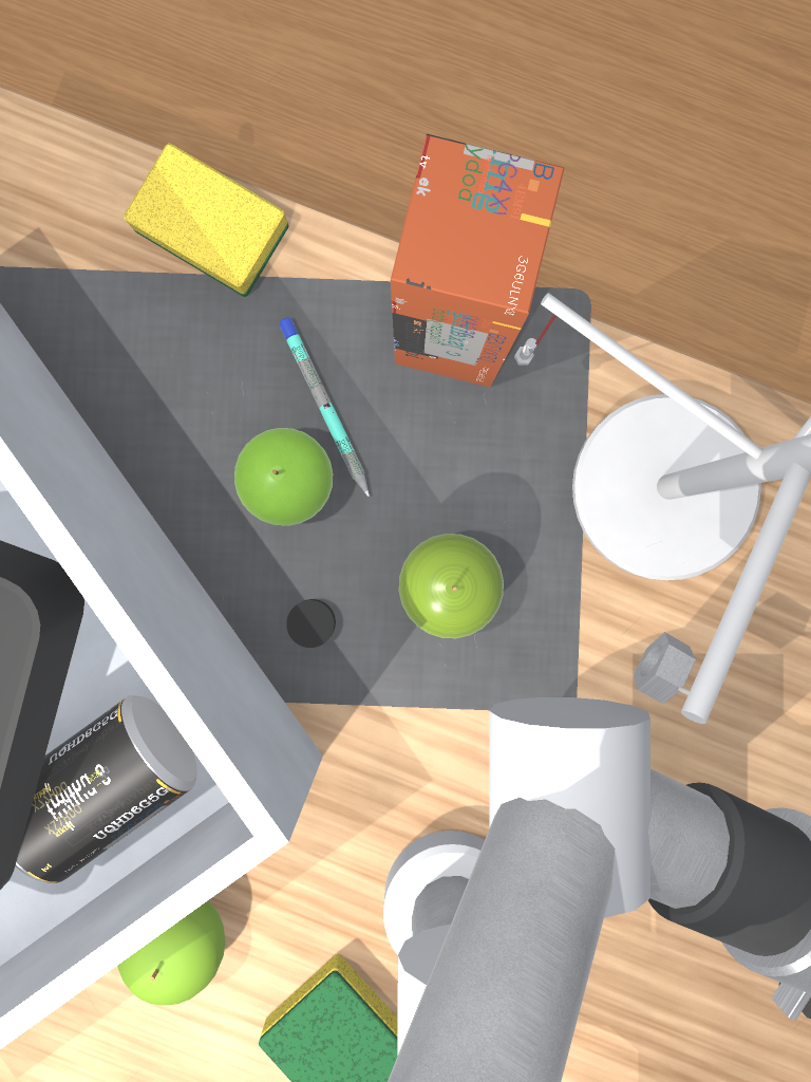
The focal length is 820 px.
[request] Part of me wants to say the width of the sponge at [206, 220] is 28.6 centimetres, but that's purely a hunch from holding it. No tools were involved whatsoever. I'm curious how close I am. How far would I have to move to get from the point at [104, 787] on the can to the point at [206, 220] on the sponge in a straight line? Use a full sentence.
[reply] Taking depth into account, the point at [104, 787] on the can and the point at [206, 220] on the sponge are 37.7 centimetres apart.
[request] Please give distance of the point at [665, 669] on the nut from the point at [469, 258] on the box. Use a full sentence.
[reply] The Euclidean distance from the point at [665, 669] on the nut to the point at [469, 258] on the box measures 21.4 centimetres.
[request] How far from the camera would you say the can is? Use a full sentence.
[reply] The camera sees the can at a depth of 50.3 centimetres.
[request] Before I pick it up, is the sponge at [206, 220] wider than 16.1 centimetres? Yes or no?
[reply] no
